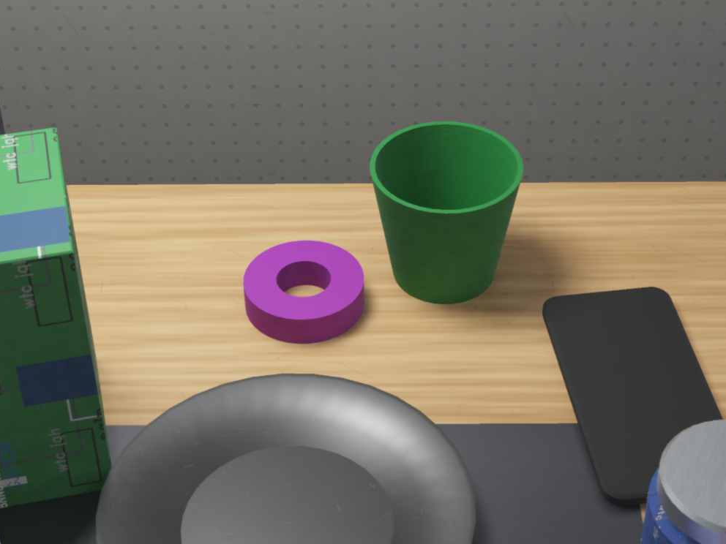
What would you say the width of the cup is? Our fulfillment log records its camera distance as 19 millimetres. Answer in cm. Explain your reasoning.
19 millimetres can't be right, so I'll go by the picture.
Depth ≈ 88.1 cm
Edges: (383, 226), (516, 196)
Span in the image = √((516 - 383)² + (226 - 196)²) = 136 px
Focal length ≈ 1560 px
True span = depth × span in the image / focal length = 88.1 × 136 / 1560 = 7.7 cm
